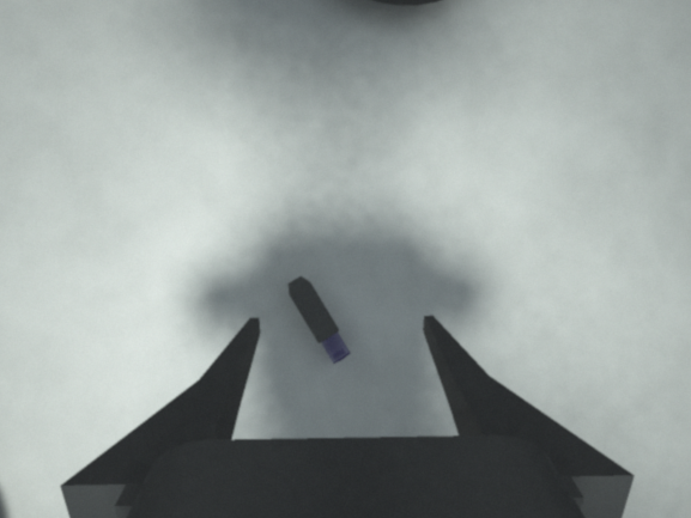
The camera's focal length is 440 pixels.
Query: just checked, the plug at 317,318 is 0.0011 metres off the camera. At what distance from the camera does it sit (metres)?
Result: It looks closer to 0.257 metres, so I'd double-check that 0.0011 metres.
